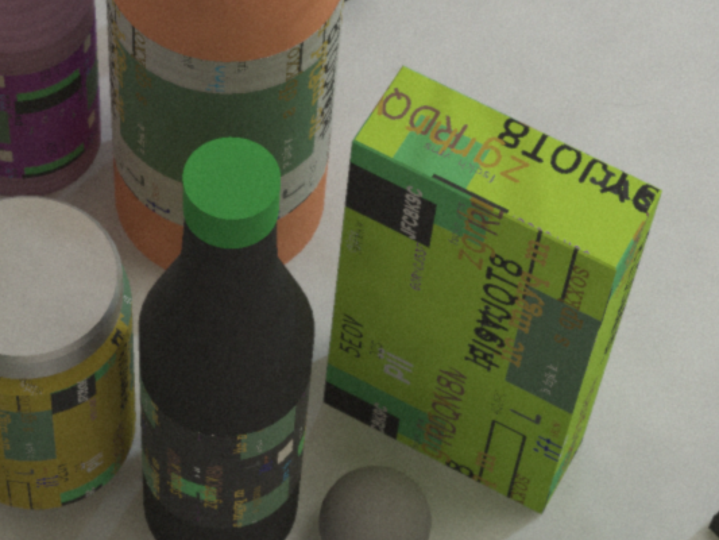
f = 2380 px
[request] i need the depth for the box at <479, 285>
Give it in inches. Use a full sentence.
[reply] The distance from the camera to the box at <479, 285> is 32.4 inches.
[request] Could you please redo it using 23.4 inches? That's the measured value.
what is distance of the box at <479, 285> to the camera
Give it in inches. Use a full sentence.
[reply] The camera is separated from the box at <479, 285> by 23.4 inches.
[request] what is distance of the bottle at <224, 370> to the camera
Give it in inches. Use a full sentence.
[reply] The z-distance from the camera to the bottle at <224, 370> is 22.3 inches.
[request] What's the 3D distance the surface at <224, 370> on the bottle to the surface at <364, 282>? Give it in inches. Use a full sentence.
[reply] As the crow flies, the surface at <224, 370> on the bottle to the surface at <364, 282> is 2.7 inches.
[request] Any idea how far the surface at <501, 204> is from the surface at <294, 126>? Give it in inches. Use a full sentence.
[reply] The vector from the surface at <501, 204> to the surface at <294, 126> has a length of 4 inches.
